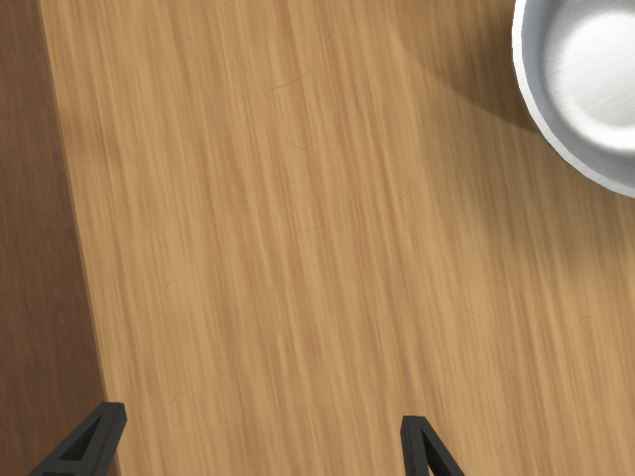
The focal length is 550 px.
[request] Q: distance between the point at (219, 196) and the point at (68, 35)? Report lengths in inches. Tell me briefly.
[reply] 3.3 in or so.
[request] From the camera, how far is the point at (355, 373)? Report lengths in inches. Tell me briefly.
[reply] The depth is 8.2 in.
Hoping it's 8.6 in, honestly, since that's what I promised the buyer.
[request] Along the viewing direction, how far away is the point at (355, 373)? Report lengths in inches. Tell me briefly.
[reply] Somewhere near 8.2 in.
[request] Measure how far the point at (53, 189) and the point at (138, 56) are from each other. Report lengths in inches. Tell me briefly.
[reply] It comes to 37.1 in.
